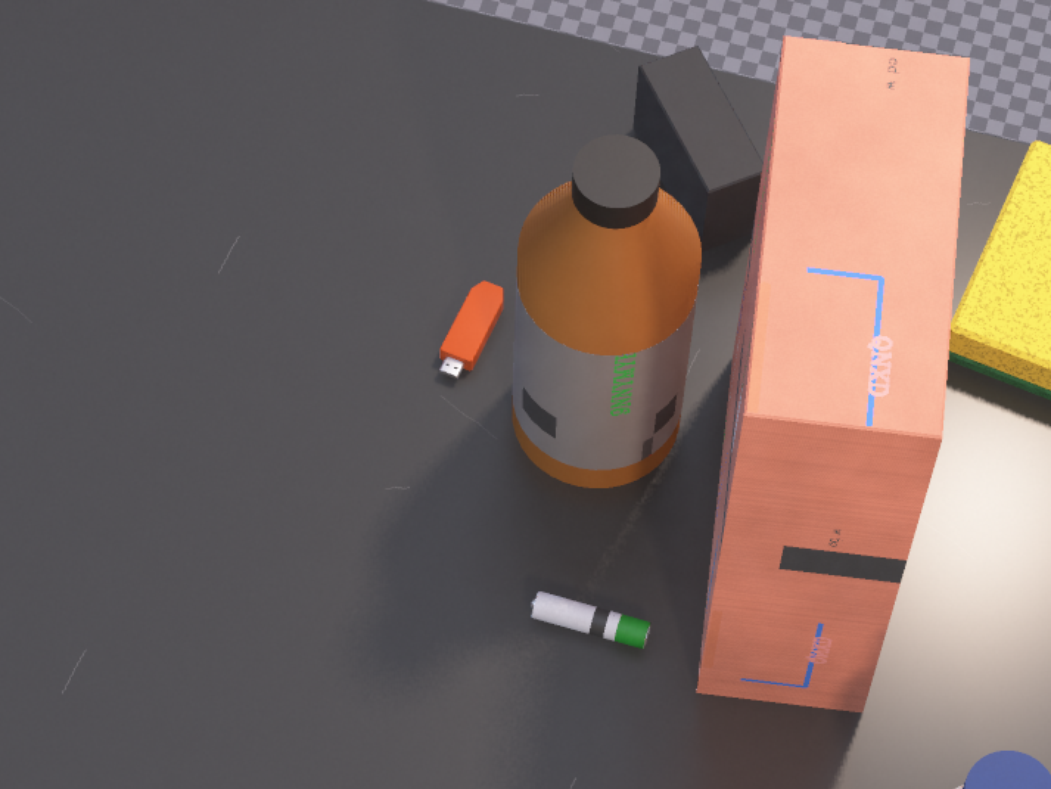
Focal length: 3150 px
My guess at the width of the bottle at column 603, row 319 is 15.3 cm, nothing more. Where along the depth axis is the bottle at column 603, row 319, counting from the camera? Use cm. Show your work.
Actual span ≈ 6.3 cm
Opposite edges: (516, 306), (692, 316)
Span in the image = sqrt((692 - 516)^2 + (316 - 306)^2) = 176 px
Depth = focal length * actual span / span in the image = 3150 * 6.3 / 176 = 112.8 cm
